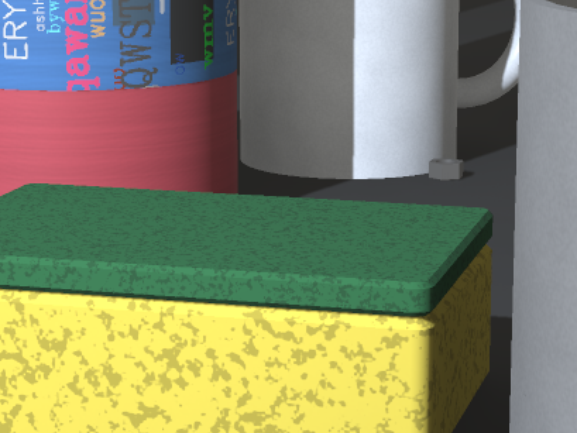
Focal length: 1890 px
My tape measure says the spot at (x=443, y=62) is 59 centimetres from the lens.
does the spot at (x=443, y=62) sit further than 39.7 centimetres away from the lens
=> yes
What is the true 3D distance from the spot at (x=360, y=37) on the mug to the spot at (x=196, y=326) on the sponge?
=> 26.2 centimetres
